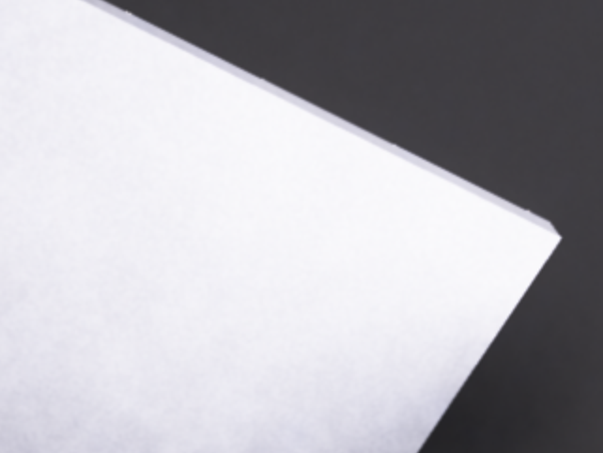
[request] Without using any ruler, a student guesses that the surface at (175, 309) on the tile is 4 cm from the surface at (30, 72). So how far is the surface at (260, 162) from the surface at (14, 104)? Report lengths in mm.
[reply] 29 mm.
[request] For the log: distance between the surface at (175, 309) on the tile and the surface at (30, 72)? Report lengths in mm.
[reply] 34 mm.
